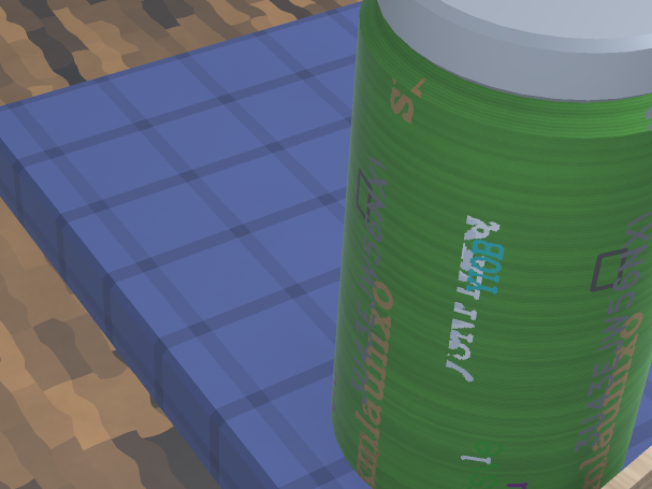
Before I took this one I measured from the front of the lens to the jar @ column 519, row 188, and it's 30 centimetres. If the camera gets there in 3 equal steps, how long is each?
10 centimetres
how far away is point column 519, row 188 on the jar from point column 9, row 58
159.4 centimetres
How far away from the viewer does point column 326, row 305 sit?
44.2 centimetres
